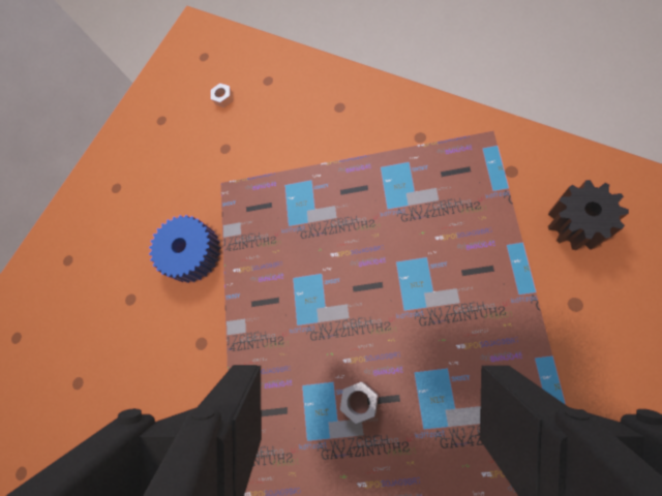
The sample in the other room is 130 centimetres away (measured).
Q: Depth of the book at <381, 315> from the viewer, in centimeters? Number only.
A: 22
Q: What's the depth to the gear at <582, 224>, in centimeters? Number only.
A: 21
